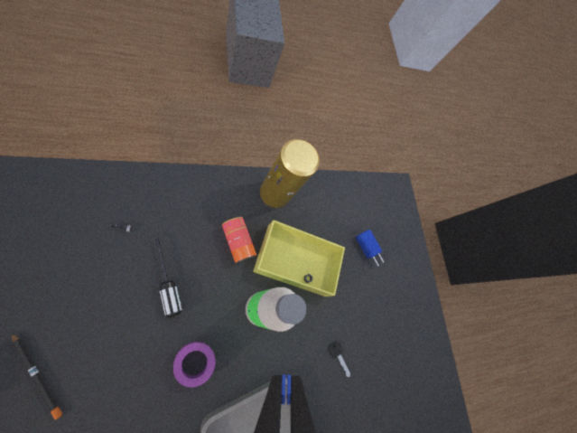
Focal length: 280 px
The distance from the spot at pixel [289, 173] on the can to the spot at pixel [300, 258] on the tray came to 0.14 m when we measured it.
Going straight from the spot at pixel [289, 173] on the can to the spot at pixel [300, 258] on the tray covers 0.14 m.
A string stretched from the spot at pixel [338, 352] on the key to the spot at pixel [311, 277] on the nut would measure 0.104 m.
